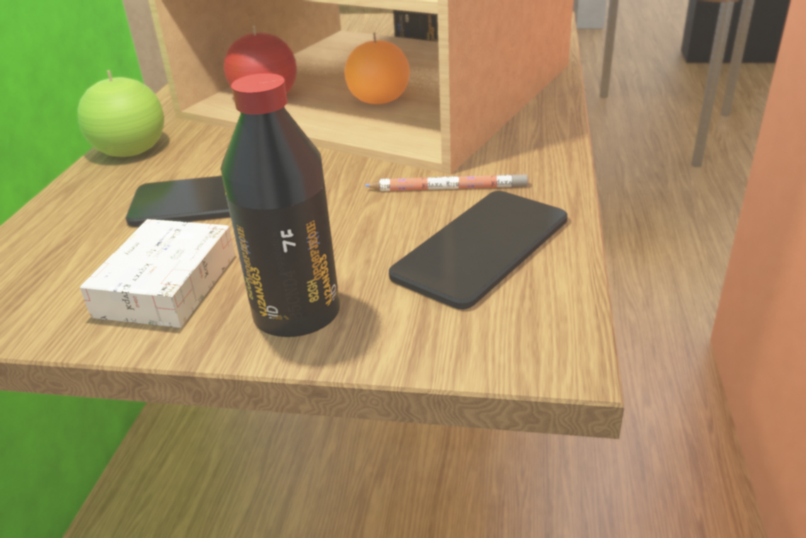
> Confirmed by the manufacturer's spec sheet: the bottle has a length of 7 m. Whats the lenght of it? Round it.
I think there's been a mix-up: it looks like 7 inches, not 7 m.
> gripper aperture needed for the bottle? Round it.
2 inches.
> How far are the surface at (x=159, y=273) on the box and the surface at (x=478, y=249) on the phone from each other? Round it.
9 inches.
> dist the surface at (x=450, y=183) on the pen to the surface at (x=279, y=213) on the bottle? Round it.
9 inches.
